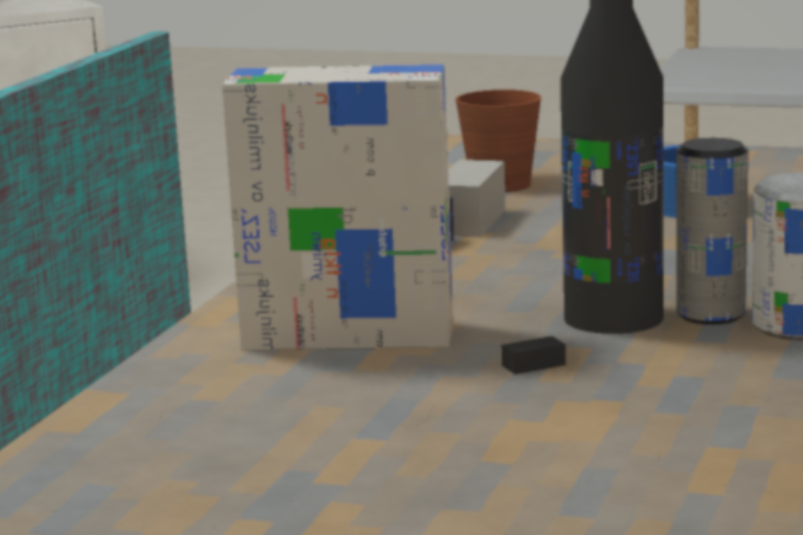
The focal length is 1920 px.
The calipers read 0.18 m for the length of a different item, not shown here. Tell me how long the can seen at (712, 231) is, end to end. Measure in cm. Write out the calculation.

Depth ≈ 142.8 cm
Edge pixels: (710, 324), (713, 138)
Span in the image = √((713 − 710)² + (324 − 138)²) = 186 px
Physical span = depth × span in the image / focal length = 142.8 × 186 / 1920 = 13.8 cm
